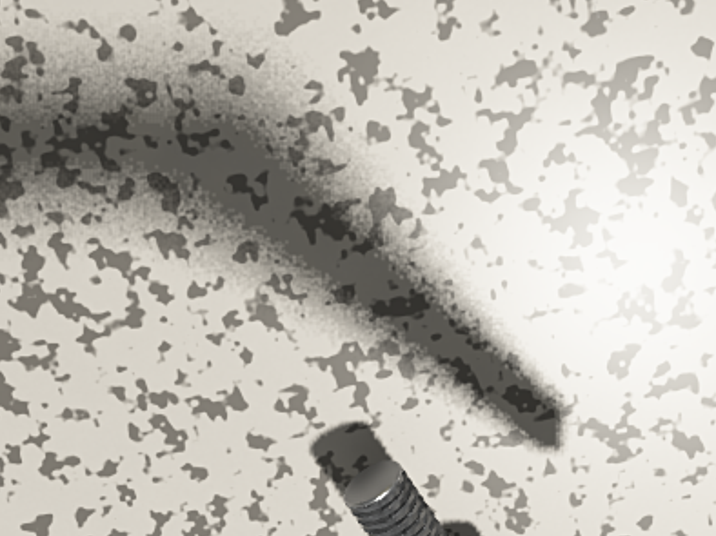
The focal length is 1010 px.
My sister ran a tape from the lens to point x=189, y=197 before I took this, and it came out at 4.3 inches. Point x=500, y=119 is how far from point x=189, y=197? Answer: 1.4 inches
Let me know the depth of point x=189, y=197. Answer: 4.3 inches
